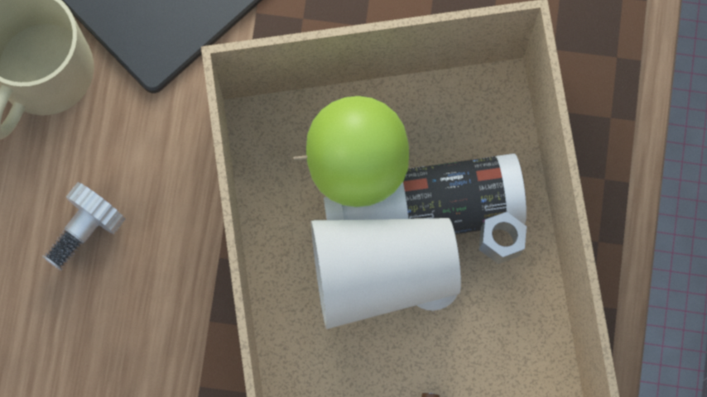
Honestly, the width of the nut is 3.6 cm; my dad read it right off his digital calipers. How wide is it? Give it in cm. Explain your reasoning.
Actual size ≈ 3.6 cm, as given
There's nothing to calculate: the width is 3.6 cm.
